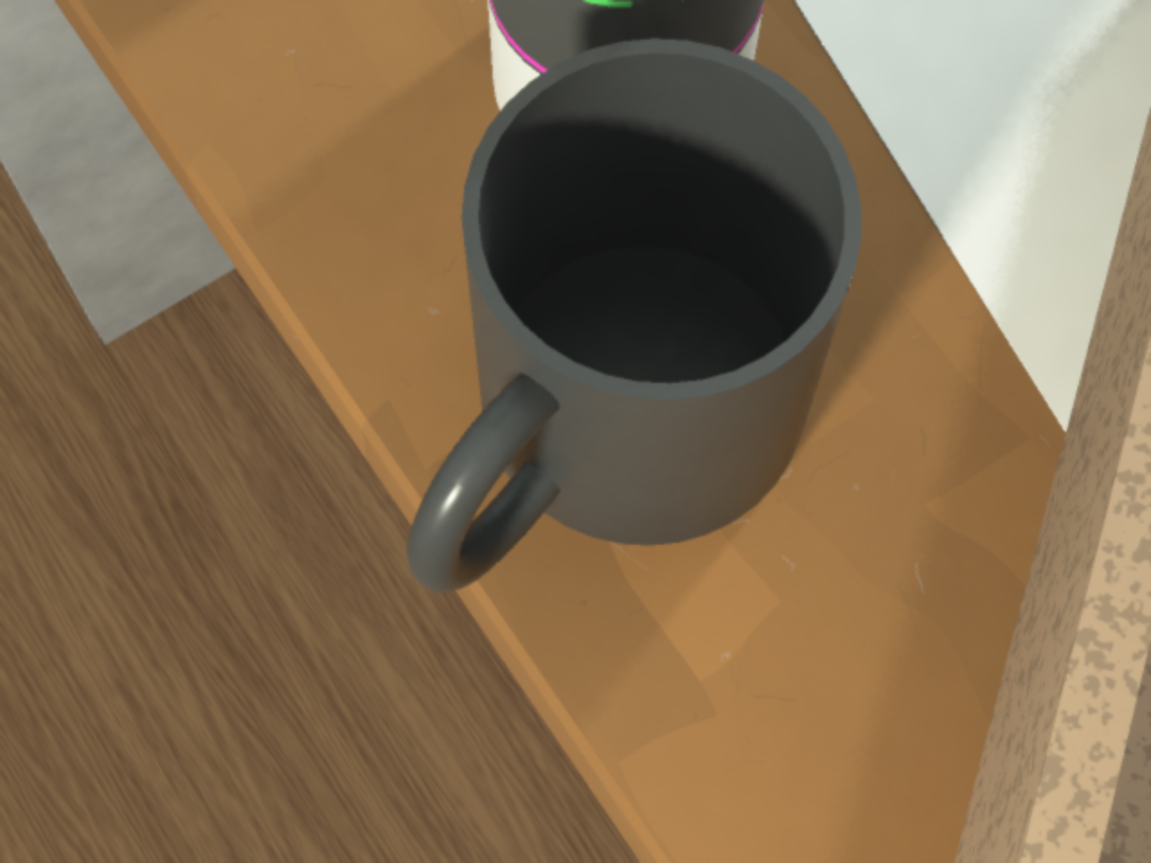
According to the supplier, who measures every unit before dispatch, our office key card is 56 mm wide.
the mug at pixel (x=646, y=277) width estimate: 66 mm
